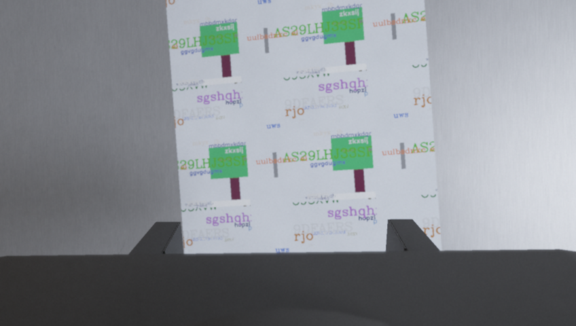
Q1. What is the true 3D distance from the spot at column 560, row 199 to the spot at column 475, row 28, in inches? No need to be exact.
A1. 6 inches

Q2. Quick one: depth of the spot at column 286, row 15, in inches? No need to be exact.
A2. 14 inches

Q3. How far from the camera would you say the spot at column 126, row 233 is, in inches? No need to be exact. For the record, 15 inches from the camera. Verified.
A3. 15 inches

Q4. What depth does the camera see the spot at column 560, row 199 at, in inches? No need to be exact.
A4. 13 inches

